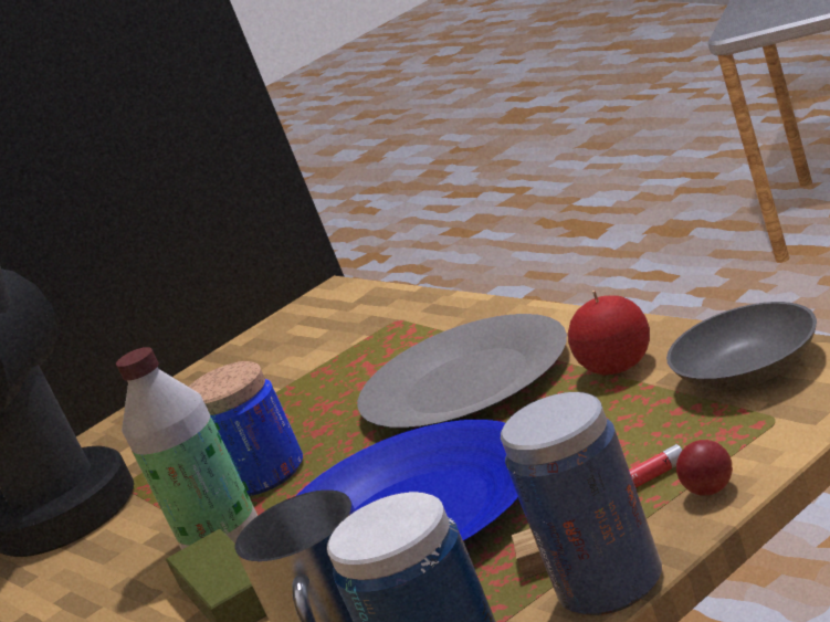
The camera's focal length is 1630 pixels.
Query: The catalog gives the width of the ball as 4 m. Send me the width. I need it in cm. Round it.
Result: That 4 m doesn't fit this picture. I'd estimate 4 centimetres.
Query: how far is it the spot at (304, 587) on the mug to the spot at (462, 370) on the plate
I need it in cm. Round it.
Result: 47 centimetres
